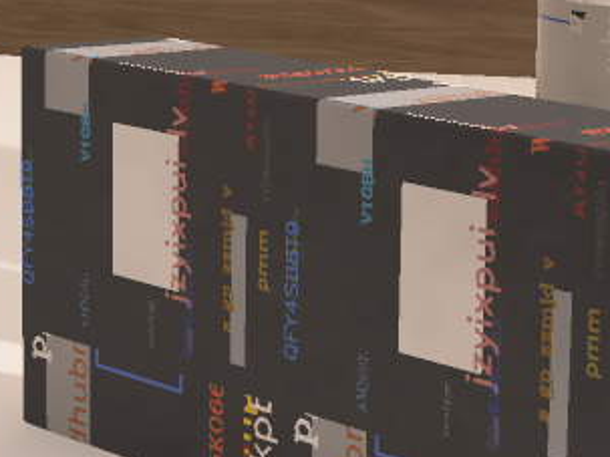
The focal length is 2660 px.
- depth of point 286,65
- About 56.4cm
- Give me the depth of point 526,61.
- About 347.8cm
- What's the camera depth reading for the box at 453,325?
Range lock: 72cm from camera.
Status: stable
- 72cm
